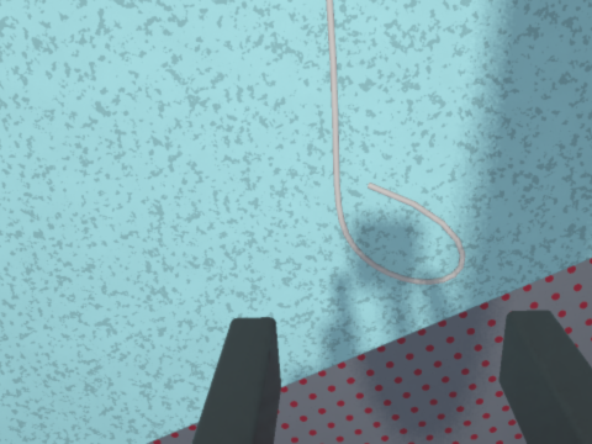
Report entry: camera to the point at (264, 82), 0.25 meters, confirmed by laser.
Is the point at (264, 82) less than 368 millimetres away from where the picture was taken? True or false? true
